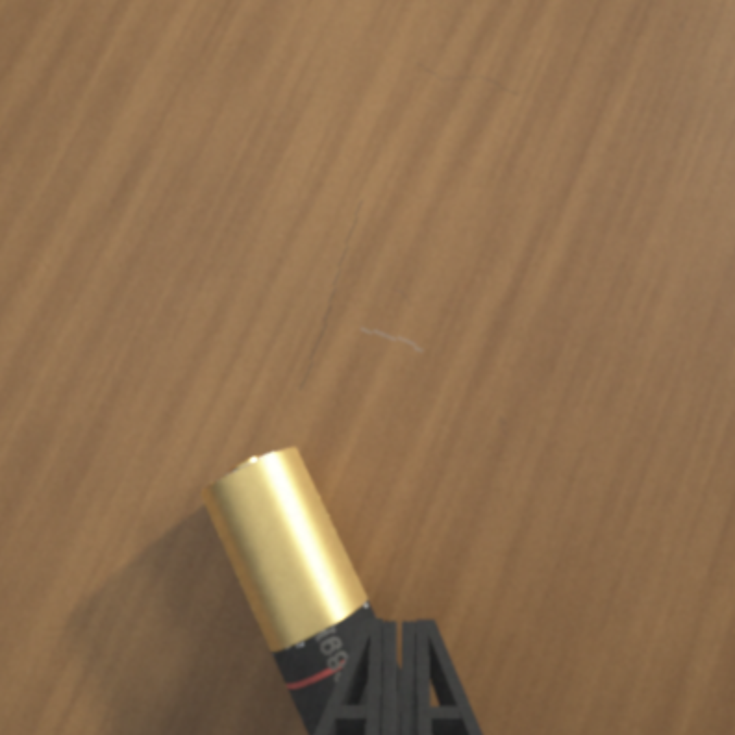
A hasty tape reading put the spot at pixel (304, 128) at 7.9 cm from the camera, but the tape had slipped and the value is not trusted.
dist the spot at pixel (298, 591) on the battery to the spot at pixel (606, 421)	6.6 cm.
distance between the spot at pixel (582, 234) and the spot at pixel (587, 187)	1 cm.
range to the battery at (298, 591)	12.3 cm.
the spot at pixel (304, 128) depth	15.4 cm.
